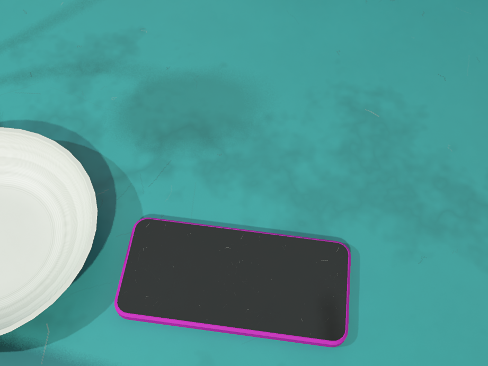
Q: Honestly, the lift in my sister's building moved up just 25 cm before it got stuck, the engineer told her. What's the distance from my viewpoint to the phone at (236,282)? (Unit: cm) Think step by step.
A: True span ~ 14.1 cm
Edge pixels: (123, 265), (349, 296)
Span in pixels = sqrt((349 - 123)**2 + (296 - 265)**2) = 228 px
Focal length ~ 570 px
Distance = focal length * true span / span in pixels = 570 * 14.1 / 228 = 35.2 cm
